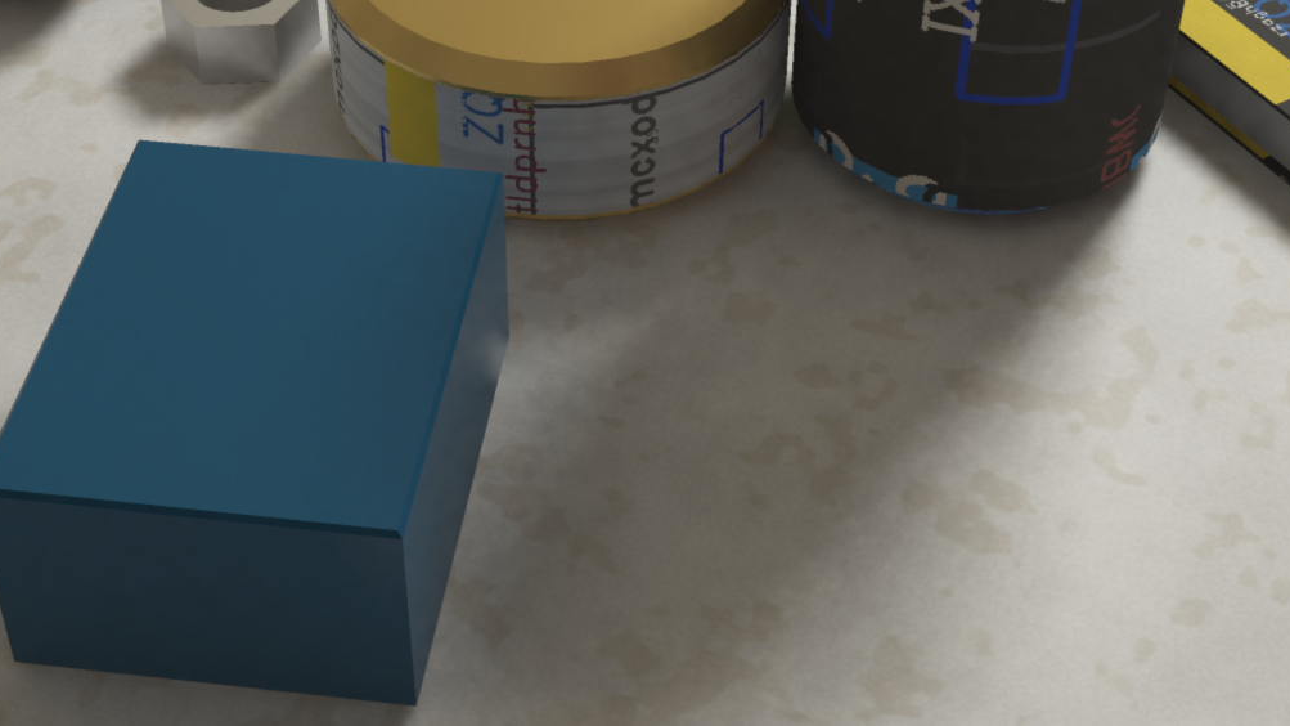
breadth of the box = 7 centimeters.
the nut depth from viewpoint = 43.1 centimeters.
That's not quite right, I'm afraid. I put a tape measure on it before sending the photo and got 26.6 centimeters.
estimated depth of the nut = 26.6 centimeters.
